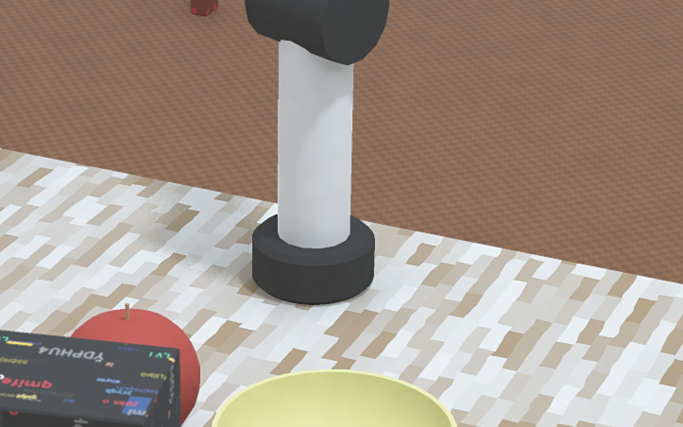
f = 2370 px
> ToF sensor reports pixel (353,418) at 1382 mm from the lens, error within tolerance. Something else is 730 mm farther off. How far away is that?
That would be 2112 mm.
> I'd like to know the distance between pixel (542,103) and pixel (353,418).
Straight line: 2278 mm.
